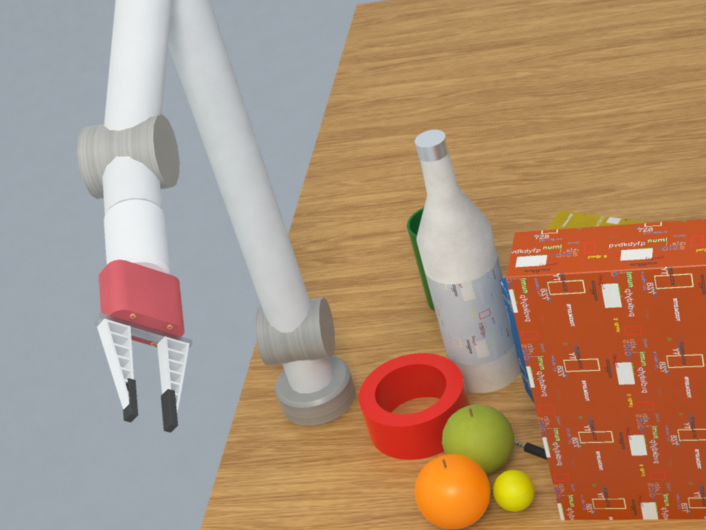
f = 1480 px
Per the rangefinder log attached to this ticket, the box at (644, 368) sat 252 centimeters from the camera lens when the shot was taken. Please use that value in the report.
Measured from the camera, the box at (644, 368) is 252 centimeters away.
